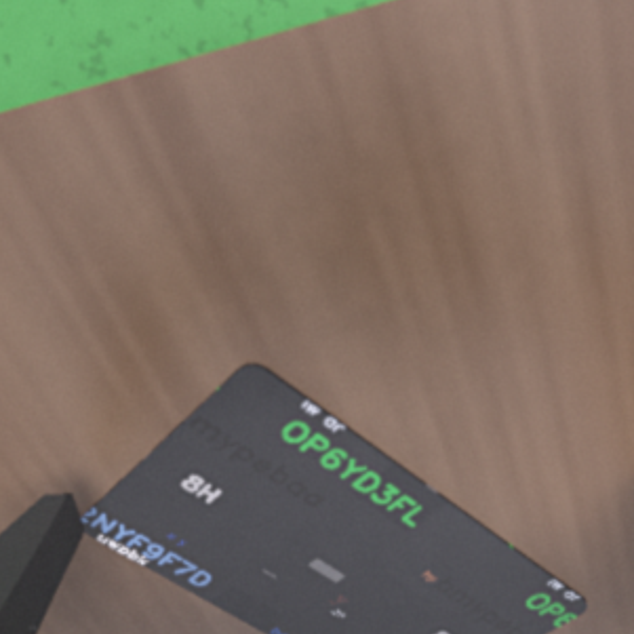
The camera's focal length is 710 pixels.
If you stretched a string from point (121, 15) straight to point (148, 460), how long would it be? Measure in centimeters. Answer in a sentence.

The straight-line distance between point (121, 15) and point (148, 460) is 7.3 cm.

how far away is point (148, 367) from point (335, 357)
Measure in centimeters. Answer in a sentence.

Taking depth into account, point (335, 357) and point (148, 367) are 3 cm apart.

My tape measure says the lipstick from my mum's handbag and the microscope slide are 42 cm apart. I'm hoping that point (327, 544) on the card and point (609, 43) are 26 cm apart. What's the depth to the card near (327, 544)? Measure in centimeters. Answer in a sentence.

The card near (327, 544) sits 13.6 cm from the camera.

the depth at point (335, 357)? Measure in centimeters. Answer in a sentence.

In camera coordinates, point (335, 357) has a depth of 11.3 cm.

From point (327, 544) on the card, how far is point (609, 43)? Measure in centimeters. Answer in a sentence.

Point (327, 544) on the card and point (609, 43) are 9.9 cm apart.

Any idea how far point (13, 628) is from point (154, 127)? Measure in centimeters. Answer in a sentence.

A string stretched from point (13, 628) to point (154, 127) would measure 7.4 cm.

